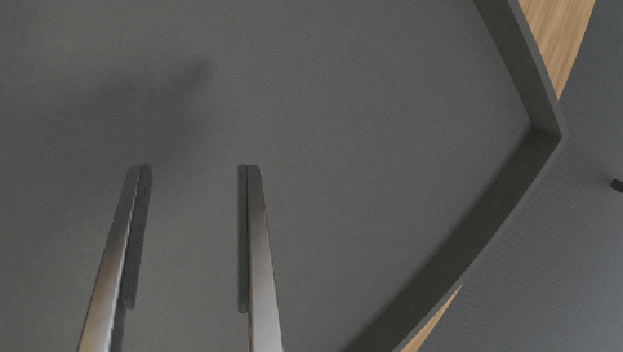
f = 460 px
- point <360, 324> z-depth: 218 mm
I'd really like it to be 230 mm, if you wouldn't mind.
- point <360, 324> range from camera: 218 mm
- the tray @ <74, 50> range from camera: 117 mm
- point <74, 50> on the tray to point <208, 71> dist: 43 mm
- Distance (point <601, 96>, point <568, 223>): 507 mm
